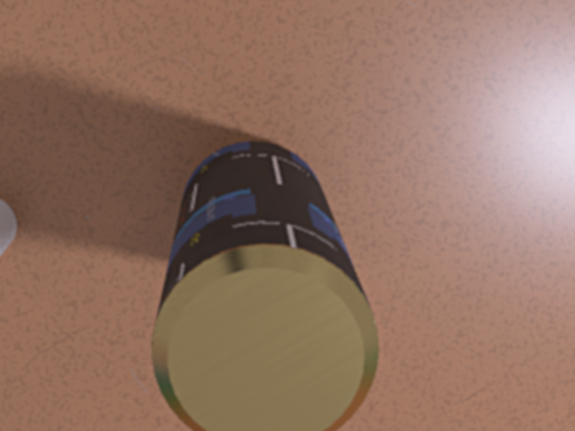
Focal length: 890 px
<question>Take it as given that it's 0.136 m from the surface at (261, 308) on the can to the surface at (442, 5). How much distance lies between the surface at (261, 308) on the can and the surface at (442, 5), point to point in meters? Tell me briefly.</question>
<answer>0.136 m, as you mentioned.</answer>
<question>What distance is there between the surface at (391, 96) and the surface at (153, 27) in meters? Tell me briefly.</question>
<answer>0.074 m</answer>
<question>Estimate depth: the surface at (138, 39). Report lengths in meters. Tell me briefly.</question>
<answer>Depth: 0.264 m.</answer>
